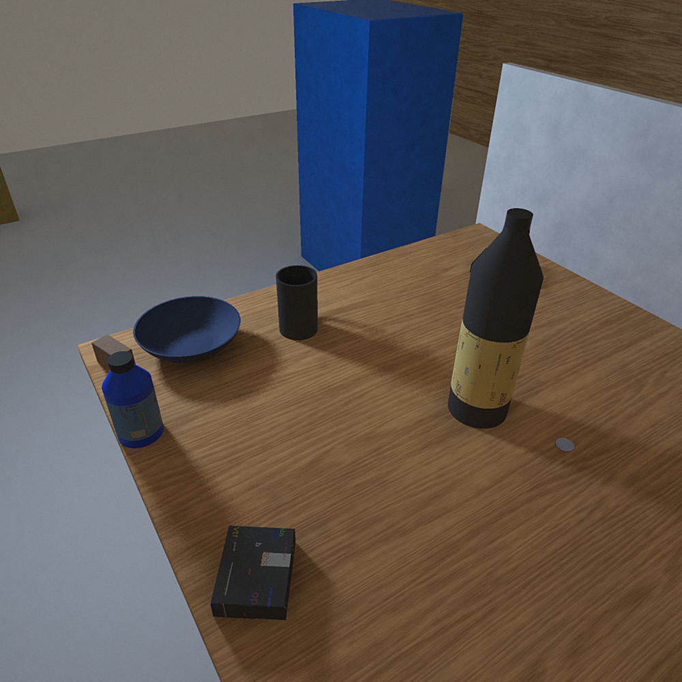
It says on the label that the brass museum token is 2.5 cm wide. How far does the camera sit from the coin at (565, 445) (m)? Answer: 0.778
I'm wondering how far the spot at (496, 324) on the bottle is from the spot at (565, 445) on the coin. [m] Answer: 0.219
